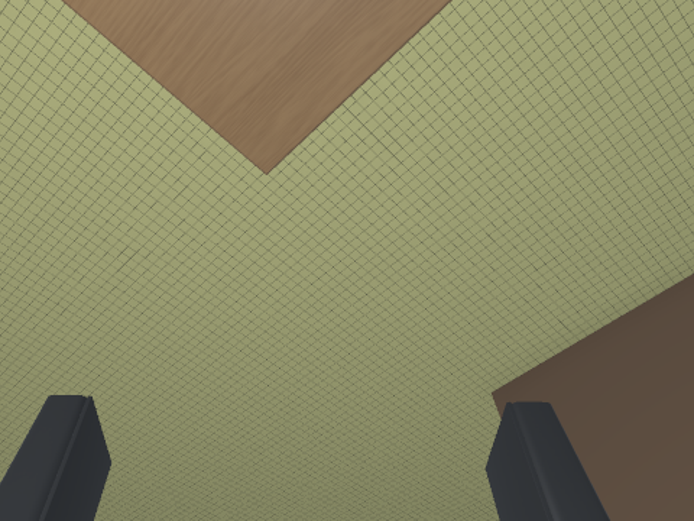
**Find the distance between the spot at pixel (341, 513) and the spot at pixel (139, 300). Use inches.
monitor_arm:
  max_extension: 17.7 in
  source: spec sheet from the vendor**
42.1 in

